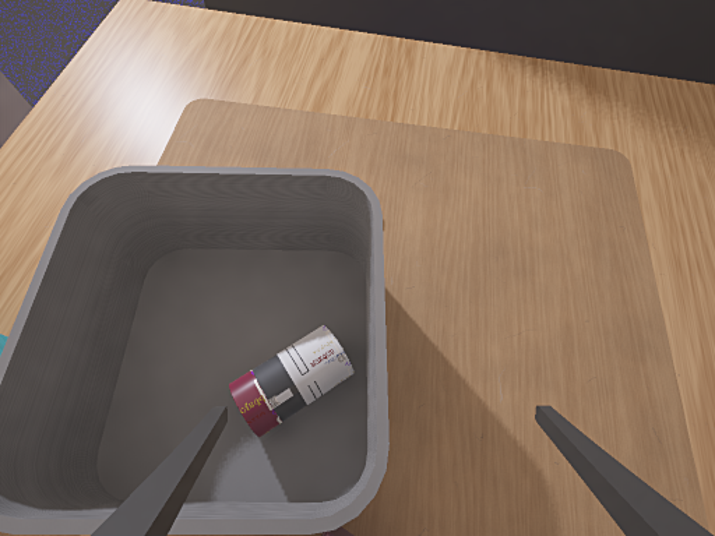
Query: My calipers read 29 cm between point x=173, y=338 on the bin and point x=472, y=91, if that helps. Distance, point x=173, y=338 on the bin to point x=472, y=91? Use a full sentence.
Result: From point x=173, y=338 on the bin to point x=472, y=91 it is 29 cm.
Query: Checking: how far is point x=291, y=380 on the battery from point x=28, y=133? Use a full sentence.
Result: From point x=291, y=380 on the battery to point x=28, y=133 it is 28.3 cm.
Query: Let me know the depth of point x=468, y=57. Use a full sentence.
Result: Point x=468, y=57 has a depth from the camera of 34.7 cm.
